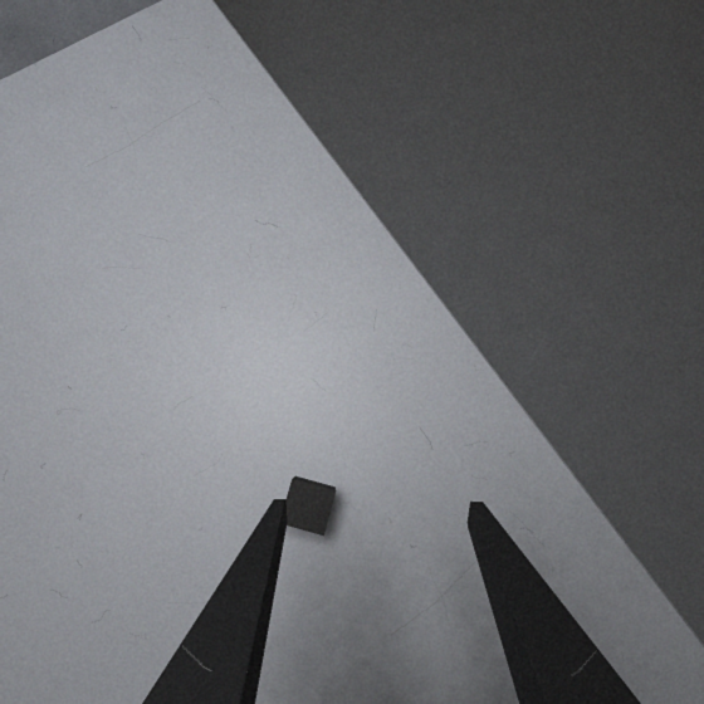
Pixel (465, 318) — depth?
Around 123.2 cm.
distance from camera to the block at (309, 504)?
Around 26.8 cm.
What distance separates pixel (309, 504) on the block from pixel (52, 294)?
Around 23 cm.
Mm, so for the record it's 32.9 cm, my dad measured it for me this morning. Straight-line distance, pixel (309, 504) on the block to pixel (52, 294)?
32.9 cm.
